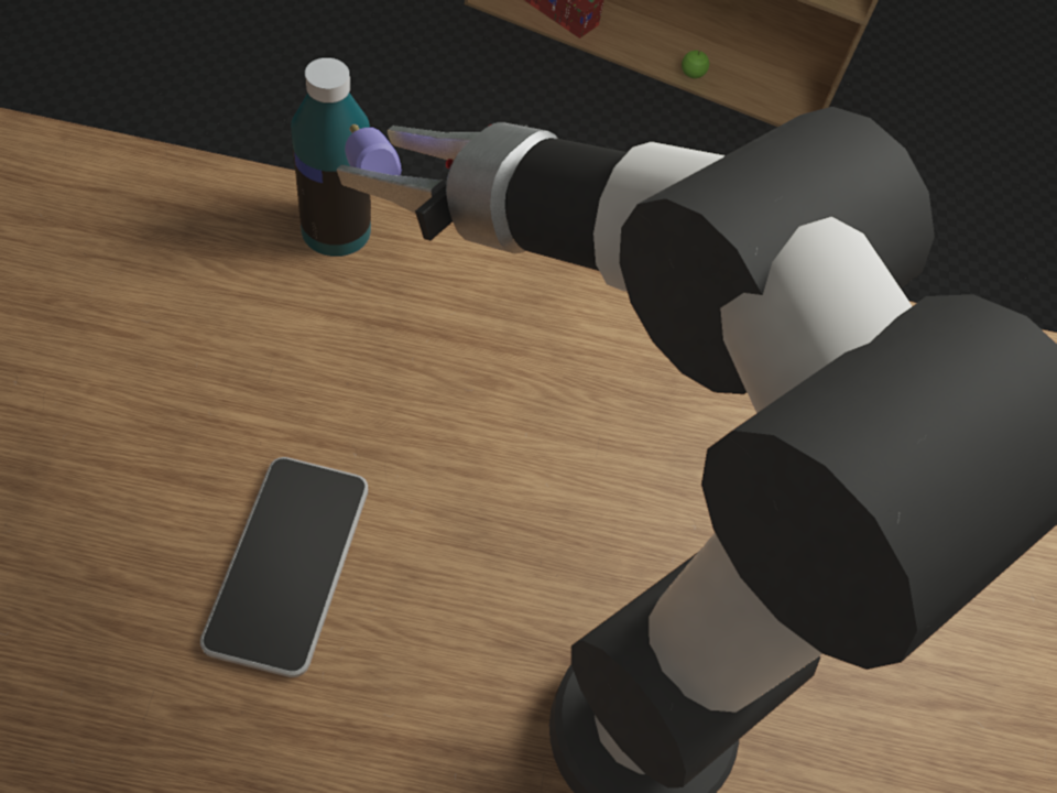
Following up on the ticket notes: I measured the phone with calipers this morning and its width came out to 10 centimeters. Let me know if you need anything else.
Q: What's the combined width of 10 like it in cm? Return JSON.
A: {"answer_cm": 100}
